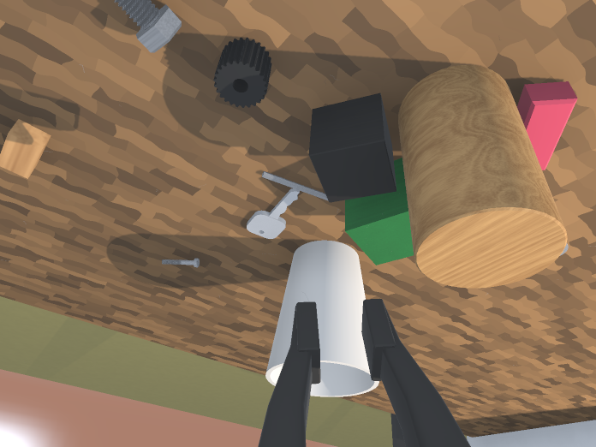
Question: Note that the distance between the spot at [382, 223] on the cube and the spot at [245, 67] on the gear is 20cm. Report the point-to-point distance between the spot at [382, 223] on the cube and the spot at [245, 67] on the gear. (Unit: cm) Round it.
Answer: 20

